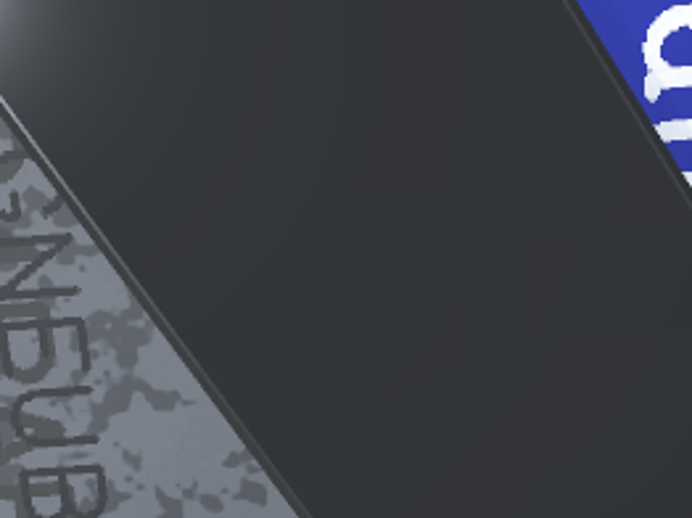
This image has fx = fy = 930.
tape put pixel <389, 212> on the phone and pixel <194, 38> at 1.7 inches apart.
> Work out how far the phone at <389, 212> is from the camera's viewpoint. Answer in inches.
6.4 inches
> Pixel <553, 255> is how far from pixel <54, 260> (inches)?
3.5 inches
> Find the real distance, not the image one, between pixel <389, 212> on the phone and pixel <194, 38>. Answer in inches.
1.7 inches
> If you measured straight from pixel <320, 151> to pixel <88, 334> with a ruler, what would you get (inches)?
2.2 inches
